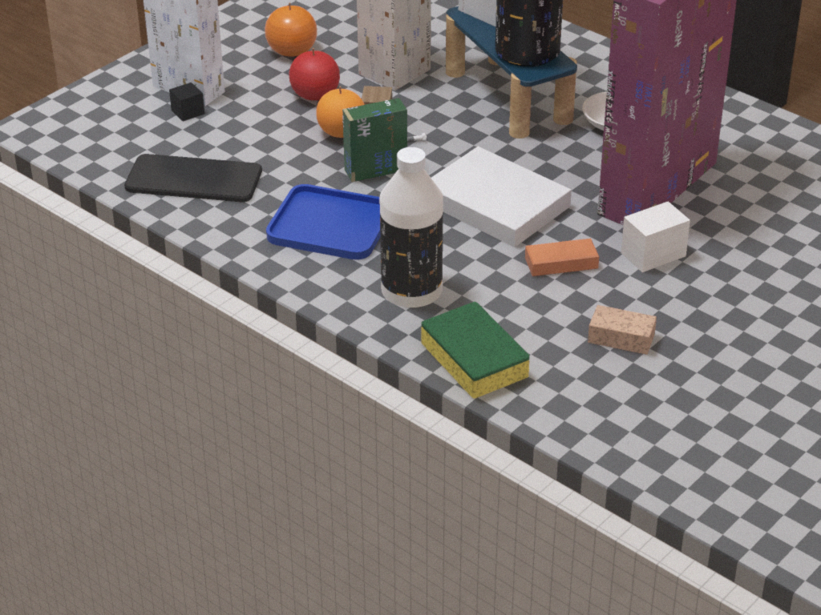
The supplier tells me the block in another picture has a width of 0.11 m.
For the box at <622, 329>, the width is 0.04 m.
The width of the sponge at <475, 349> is 0.08 m.
